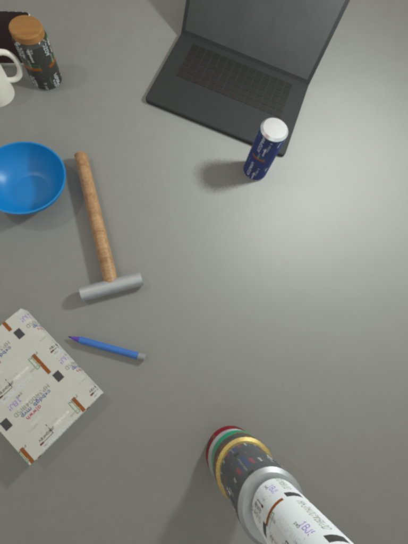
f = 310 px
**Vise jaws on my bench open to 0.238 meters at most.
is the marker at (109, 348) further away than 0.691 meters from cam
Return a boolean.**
false

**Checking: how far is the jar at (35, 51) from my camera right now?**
0.593 meters

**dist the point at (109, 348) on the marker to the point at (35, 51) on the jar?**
0.581 meters

